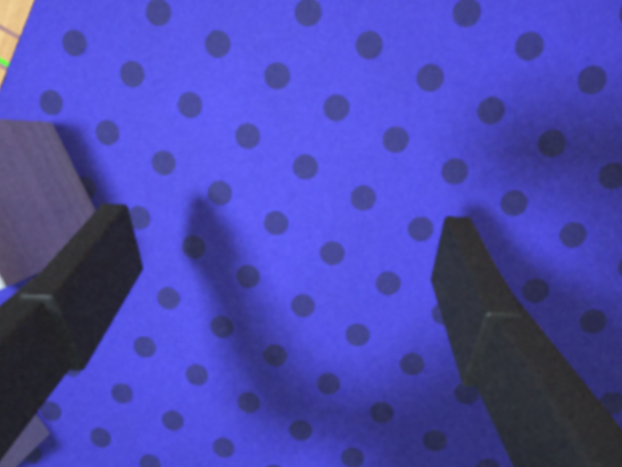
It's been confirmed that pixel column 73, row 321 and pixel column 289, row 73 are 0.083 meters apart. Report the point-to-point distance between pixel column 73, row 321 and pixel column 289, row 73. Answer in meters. The 3D distance between pixel column 73, row 321 and pixel column 289, row 73 comes to 0.083 m.
